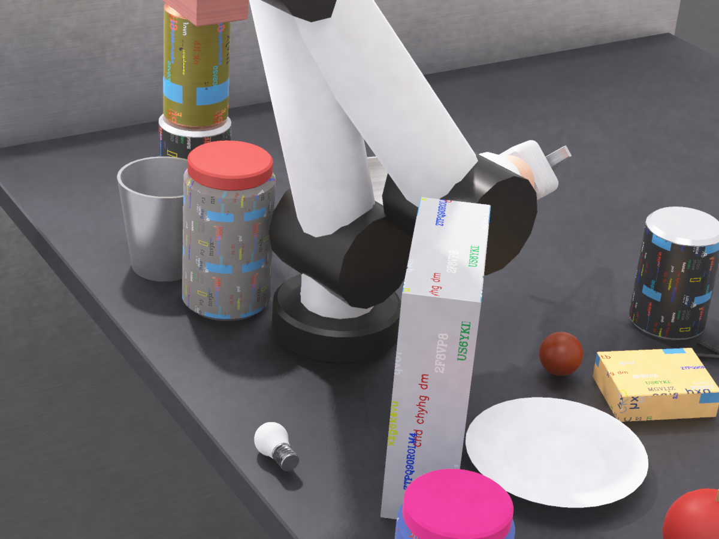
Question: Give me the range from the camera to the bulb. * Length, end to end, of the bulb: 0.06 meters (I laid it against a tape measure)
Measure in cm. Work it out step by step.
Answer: Physical size ≈ 6.0 cm, as given
Opposite edges: (263, 424), (287, 471)
Apparent size = √((287 − 263)² + (471 − 424)²) = 53 px
Focal length ≈ 1500 px
Distance = focal length × physical size ÷ apparent size = 1500 × 6.0 ÷ 53 = 169.8 cm
